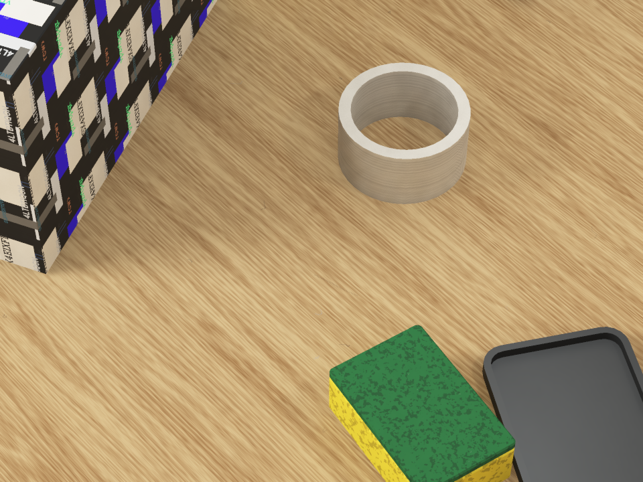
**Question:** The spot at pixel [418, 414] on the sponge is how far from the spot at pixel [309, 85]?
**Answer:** About 0.332 metres

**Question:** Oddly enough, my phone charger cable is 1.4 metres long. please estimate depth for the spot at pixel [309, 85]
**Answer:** About 1.347 metres

